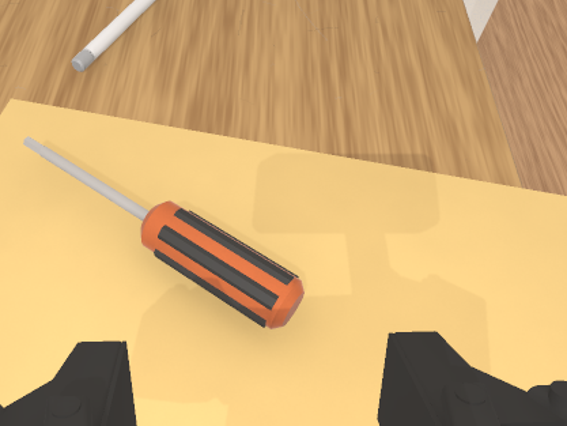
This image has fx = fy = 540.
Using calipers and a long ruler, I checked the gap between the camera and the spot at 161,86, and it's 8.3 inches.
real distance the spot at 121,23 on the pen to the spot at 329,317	6 inches.
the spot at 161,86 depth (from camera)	8.3 inches.
